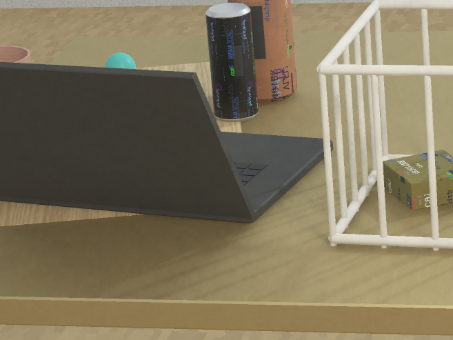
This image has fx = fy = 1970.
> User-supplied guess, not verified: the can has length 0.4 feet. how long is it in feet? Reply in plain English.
Estimated 0.5 feet.
